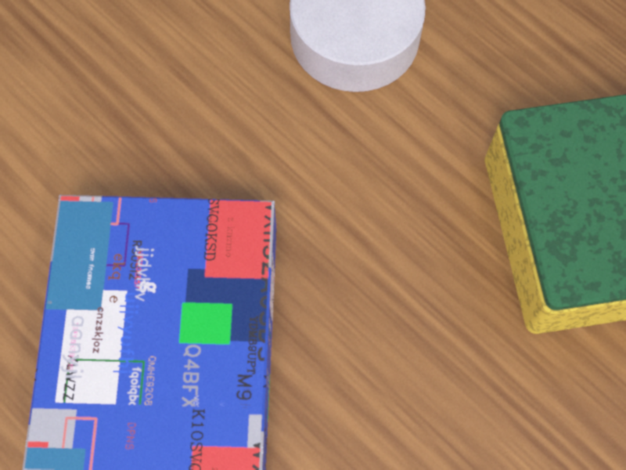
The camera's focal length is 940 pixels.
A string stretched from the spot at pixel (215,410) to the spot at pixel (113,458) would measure 3 centimeters.
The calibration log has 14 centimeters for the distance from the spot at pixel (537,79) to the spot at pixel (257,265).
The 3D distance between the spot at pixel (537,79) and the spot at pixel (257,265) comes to 14 centimeters.
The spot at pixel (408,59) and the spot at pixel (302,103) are 4 centimeters apart.
